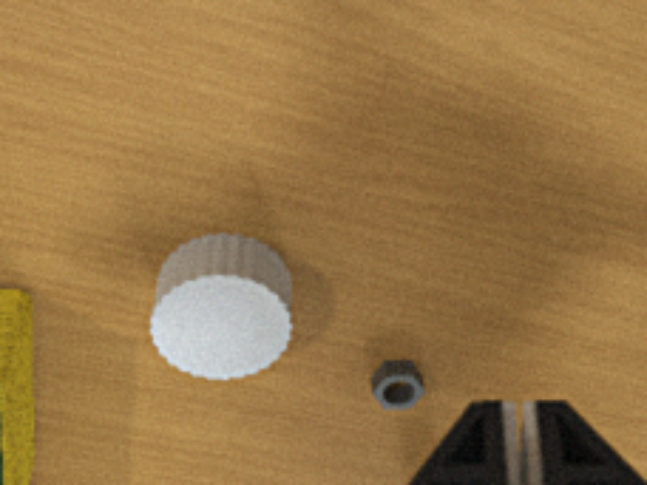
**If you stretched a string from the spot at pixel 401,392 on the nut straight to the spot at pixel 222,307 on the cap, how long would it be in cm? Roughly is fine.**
7

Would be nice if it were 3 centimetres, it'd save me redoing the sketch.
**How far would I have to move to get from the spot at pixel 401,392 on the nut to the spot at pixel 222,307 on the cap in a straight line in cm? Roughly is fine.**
7

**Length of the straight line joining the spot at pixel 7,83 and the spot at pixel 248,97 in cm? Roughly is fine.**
5

